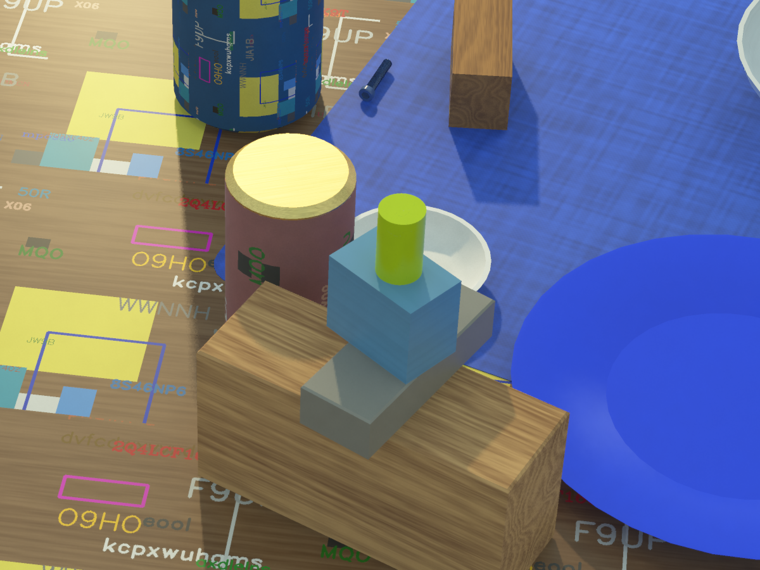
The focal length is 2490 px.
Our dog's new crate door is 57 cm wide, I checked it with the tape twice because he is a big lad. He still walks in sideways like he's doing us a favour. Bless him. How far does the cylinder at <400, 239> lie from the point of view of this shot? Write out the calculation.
True span: about 2.1 cm
Opposite edges: (377, 237), (424, 240)
Span in the image = sqrt((424 - 377)^2 + (240 - 237)^2) = 47 px
Depth = focal length * true span / span in the image = 2490 * 2.1 / 47 = 111.3 cm
